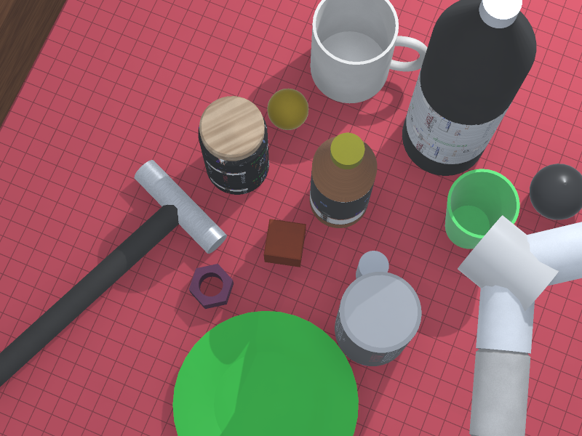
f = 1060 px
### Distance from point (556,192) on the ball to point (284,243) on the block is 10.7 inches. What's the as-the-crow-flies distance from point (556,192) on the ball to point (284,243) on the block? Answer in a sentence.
Measured in 3D, the distance from point (556,192) on the ball to point (284,243) on the block is 10.7 inches.

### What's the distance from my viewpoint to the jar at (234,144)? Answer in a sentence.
Along the camera's viewing axis, the jar at (234,144) is 38.4 inches out.

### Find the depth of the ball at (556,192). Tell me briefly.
The scene depth at the ball at (556,192) is 40.8 inches.

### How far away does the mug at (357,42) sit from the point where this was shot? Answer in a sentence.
Relative to the camera, the mug at (357,42) sits at a depth of 44.5 inches.

